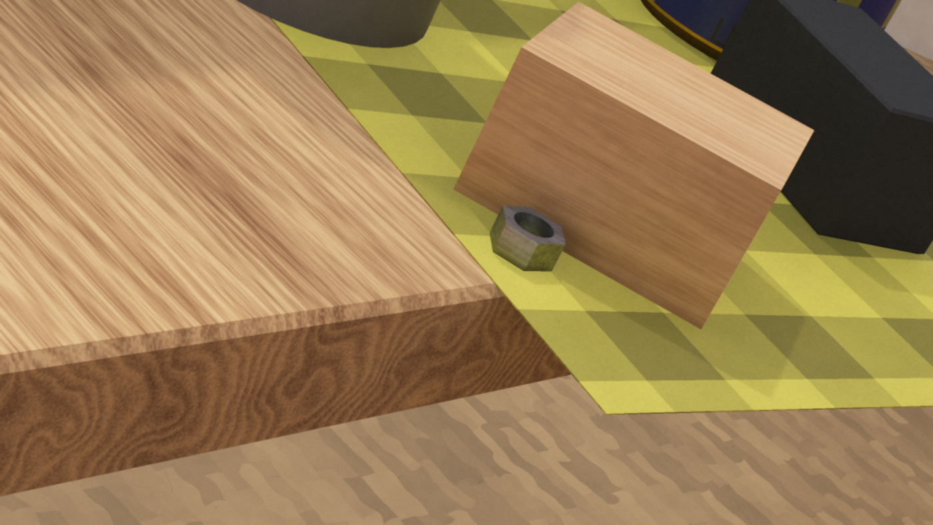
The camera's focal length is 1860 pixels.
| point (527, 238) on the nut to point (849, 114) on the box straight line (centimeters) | 11.6 |
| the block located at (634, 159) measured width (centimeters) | 5.8 |
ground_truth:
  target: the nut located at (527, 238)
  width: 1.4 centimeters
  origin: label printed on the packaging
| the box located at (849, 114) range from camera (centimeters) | 42.7 |
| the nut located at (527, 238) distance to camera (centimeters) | 35 |
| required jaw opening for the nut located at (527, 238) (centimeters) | 1.4 |
